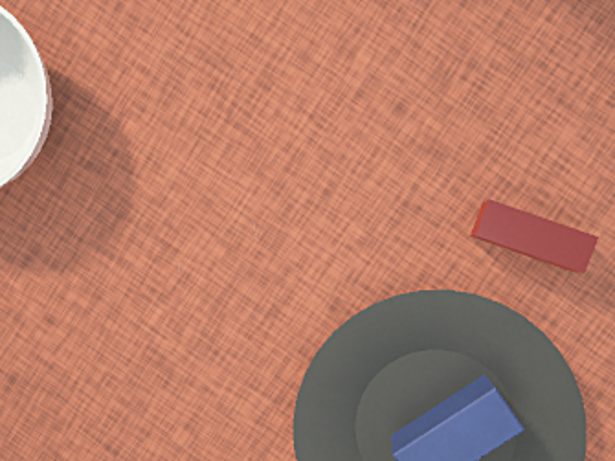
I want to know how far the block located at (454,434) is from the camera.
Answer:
295 mm
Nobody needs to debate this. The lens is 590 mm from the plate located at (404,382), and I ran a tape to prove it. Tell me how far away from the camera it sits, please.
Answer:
590 mm
